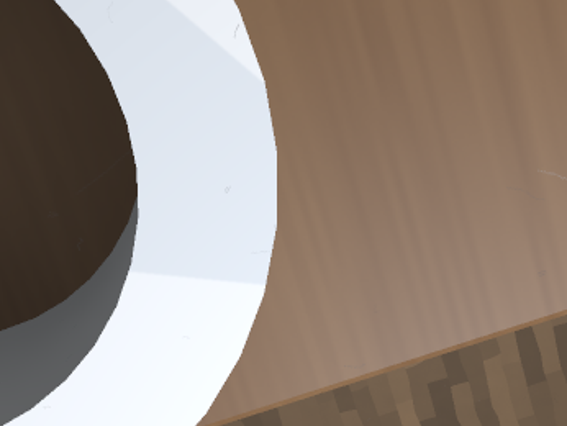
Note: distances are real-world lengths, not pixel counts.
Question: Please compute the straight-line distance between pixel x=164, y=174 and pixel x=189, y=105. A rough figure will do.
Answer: 1 cm

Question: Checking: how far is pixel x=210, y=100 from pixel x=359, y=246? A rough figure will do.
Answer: 7 cm

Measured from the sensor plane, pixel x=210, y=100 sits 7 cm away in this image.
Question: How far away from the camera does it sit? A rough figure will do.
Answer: 7 cm

